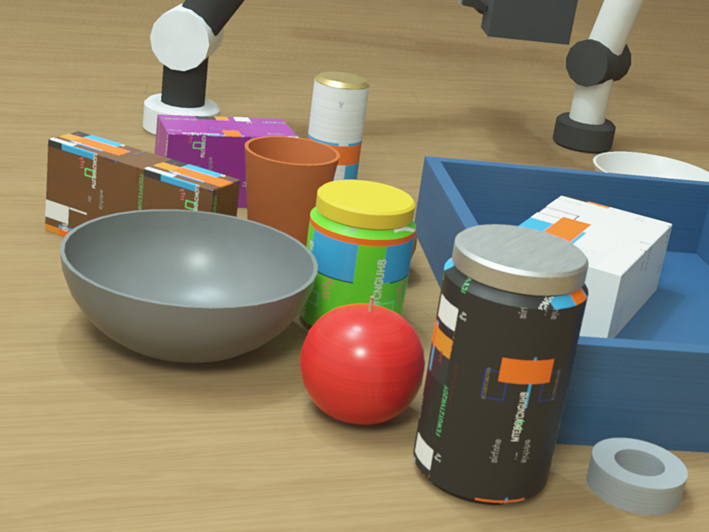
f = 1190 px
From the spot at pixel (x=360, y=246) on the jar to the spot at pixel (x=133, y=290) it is 18 cm.
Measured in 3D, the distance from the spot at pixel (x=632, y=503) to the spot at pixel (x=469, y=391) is 13.3 cm.
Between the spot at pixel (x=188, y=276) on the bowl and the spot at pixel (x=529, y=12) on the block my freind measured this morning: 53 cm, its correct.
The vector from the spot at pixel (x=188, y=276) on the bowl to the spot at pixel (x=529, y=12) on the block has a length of 53 cm.
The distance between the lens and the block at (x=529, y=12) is 126.3 cm.
